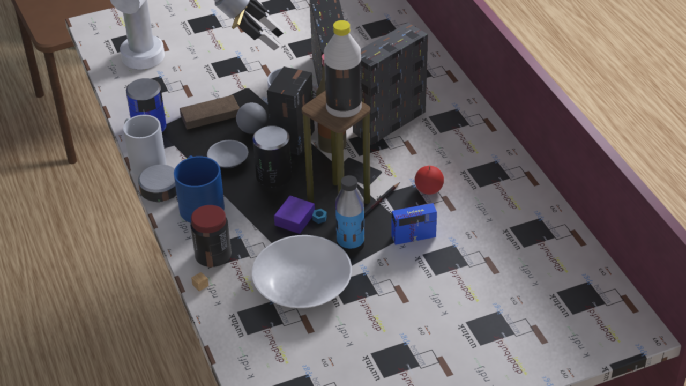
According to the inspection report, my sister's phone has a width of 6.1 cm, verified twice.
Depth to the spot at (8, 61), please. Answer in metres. 4.36 meters
